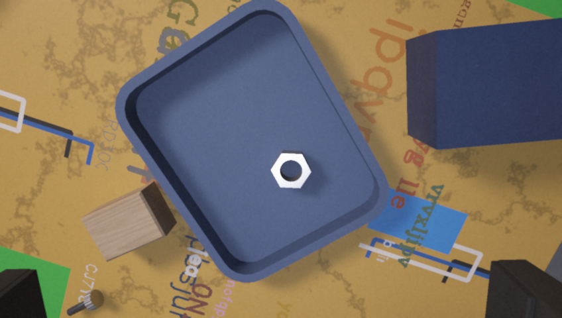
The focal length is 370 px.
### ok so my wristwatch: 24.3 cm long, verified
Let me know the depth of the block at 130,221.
20.4 cm

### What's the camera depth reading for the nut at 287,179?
20.9 cm

